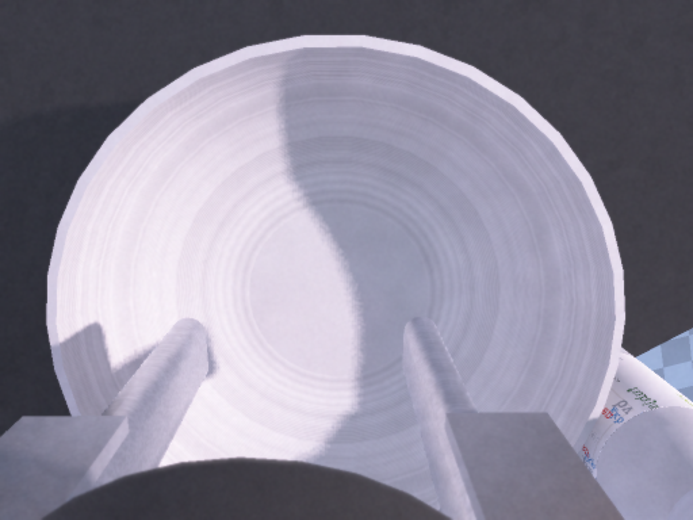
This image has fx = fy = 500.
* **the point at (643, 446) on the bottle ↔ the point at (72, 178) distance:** 0.223 meters
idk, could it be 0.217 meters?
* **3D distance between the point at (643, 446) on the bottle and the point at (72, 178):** 0.223 meters
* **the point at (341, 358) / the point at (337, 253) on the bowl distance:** 0.046 meters
